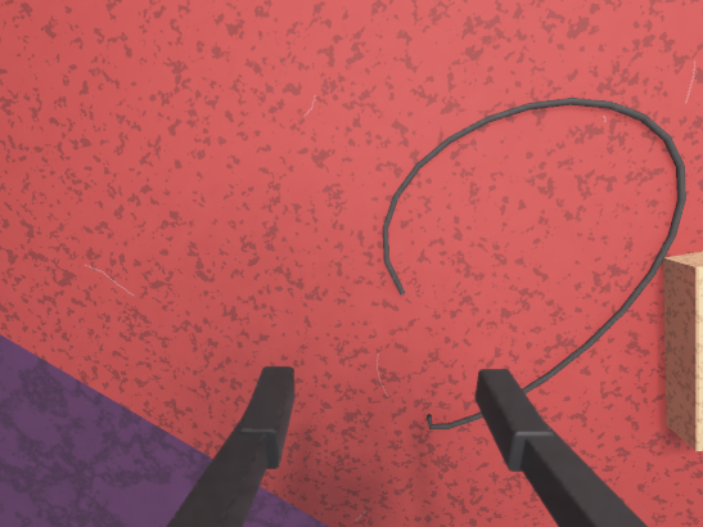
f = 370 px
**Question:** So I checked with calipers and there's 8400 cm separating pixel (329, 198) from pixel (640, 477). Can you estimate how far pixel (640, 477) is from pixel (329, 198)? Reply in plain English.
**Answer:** It looks closer to 27.5 cm, so I'd double-check that 8400 cm.

